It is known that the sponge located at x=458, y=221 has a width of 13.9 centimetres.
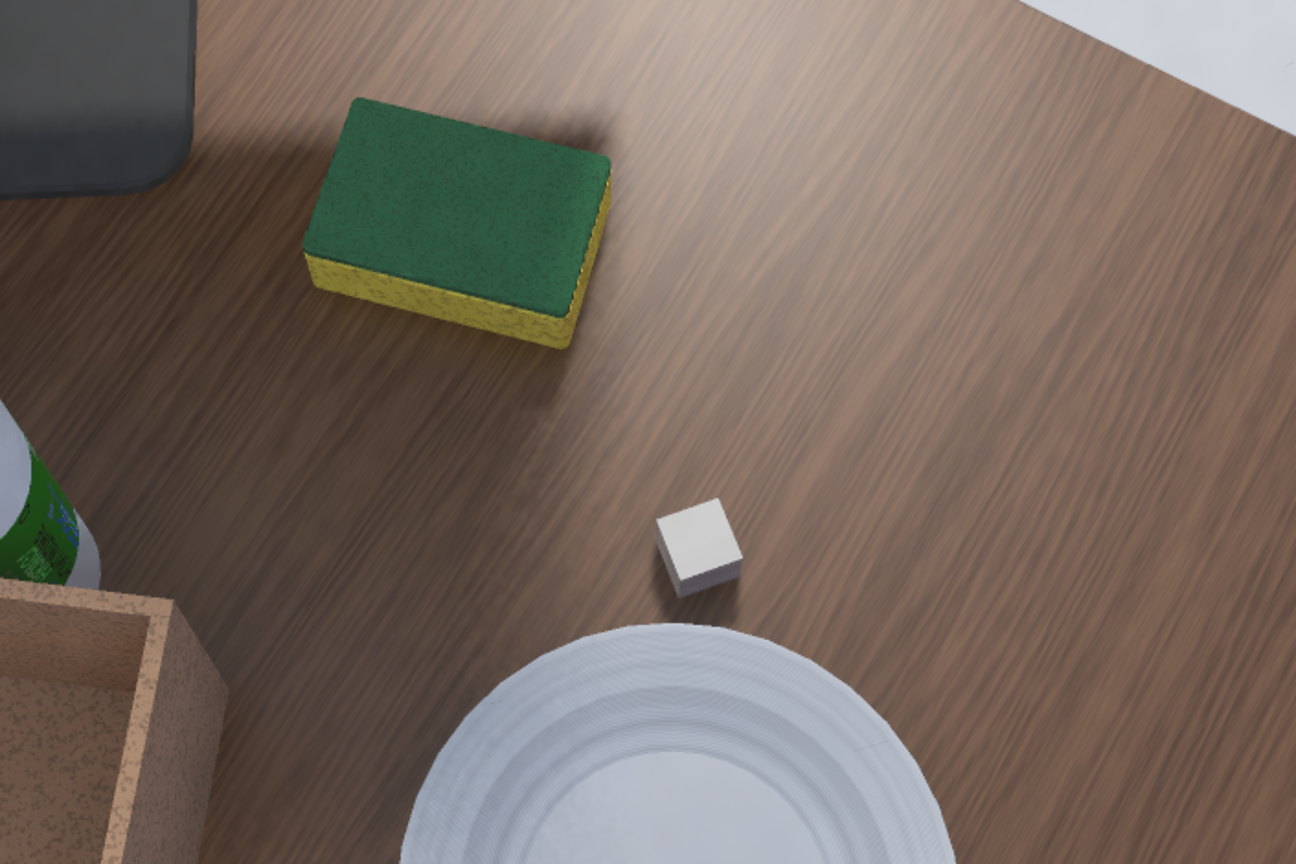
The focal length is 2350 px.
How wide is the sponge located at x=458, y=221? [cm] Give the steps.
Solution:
Actual span = 13.9 cm (your figure)
No estimate is needed, so the answer is 13.9 cm.
